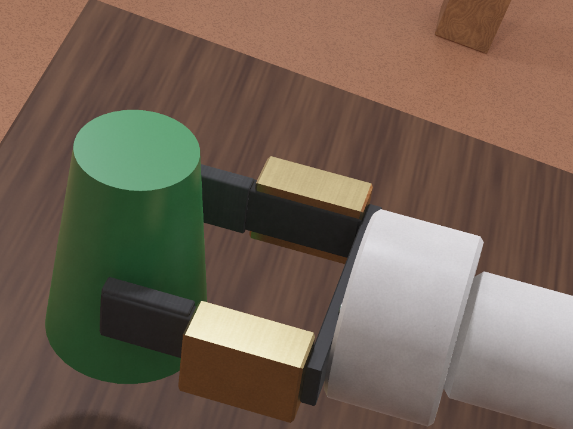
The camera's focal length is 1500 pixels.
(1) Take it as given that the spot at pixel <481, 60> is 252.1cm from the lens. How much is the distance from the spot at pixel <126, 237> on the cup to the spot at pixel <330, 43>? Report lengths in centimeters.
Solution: 182.4
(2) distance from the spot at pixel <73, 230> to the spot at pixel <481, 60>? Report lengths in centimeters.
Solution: 194.4
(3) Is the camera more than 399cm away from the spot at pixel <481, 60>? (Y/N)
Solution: N
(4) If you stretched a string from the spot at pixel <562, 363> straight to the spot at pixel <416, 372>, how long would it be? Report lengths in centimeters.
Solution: 6
